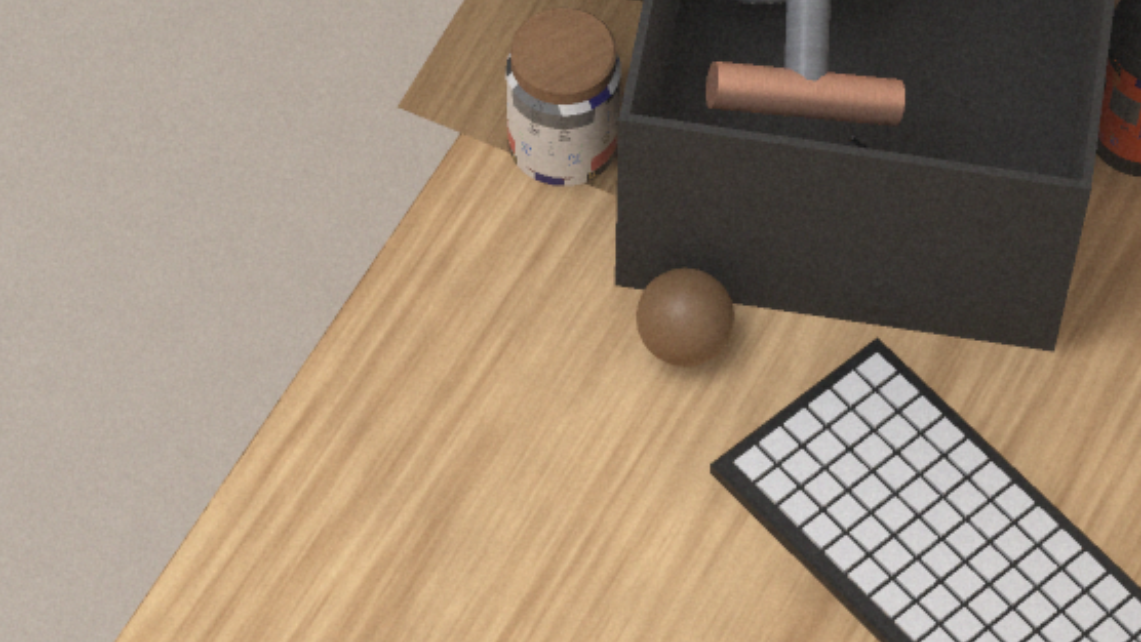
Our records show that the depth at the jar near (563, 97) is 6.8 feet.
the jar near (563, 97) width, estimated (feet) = 0.2
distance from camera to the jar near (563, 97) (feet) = 6.8
